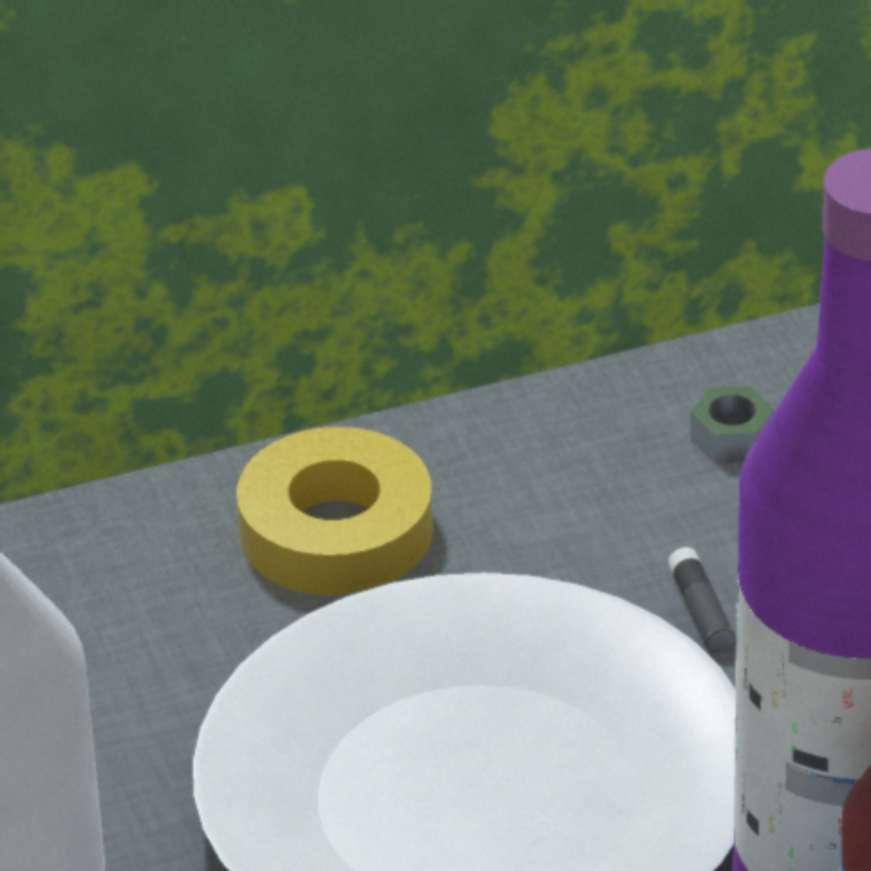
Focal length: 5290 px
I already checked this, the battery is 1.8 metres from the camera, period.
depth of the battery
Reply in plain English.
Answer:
The camera is separated from the battery by 1.8 metres.
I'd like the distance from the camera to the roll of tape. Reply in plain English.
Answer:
The z-distance from the camera to the roll of tape is 1.8 metres.
